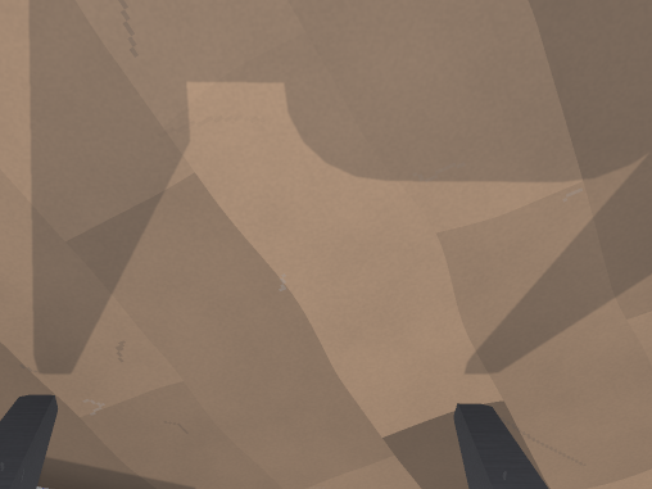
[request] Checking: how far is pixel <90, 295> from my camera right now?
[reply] 0.124 meters
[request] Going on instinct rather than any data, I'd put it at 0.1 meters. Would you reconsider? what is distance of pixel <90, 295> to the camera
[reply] 0.124 meters
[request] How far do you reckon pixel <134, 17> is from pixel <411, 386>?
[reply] 0.097 meters
